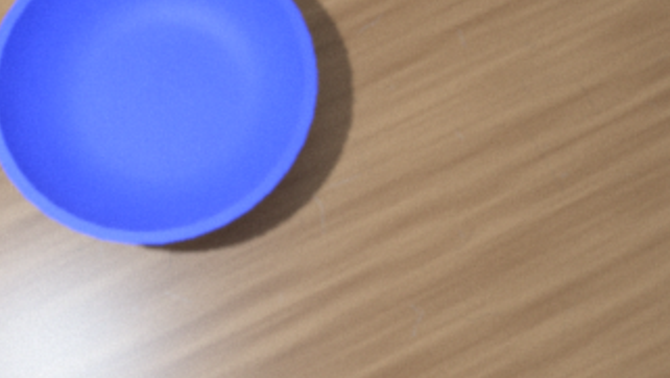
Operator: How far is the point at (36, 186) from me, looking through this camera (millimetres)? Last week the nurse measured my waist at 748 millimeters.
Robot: 219
